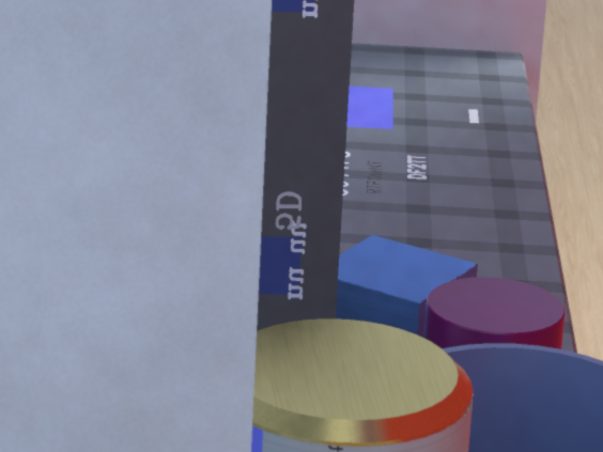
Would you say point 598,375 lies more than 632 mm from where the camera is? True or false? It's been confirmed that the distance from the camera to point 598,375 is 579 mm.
False.
